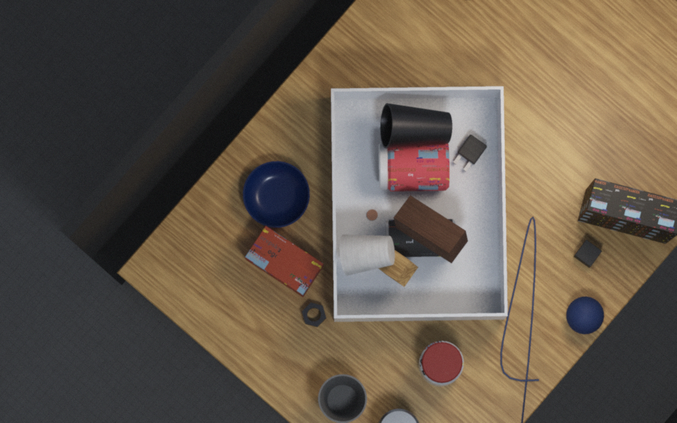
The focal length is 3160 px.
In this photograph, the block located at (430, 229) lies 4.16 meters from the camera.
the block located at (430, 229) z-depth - 4.16 meters.
